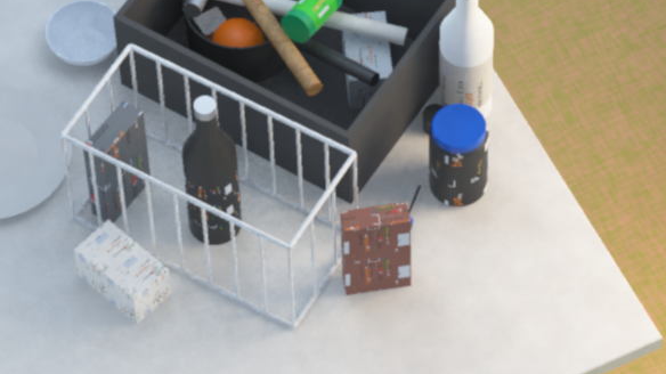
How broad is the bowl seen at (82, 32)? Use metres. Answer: Close to 0.1 metres.
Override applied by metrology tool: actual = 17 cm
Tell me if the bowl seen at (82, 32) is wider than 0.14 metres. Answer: yep
